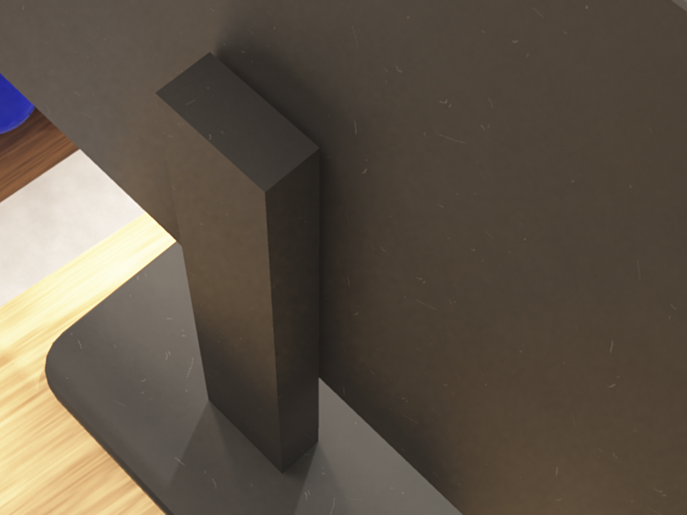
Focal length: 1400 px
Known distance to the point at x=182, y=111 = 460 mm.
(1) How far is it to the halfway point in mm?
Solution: That would be 230 mm.
